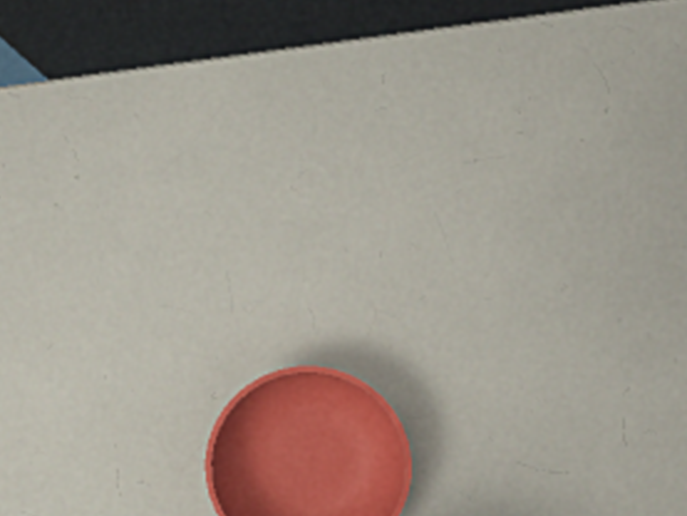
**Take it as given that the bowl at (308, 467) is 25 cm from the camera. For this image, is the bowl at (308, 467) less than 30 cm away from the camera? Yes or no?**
Yes.

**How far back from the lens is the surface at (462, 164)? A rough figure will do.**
~26 cm.

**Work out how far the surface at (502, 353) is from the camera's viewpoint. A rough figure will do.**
~26 cm.

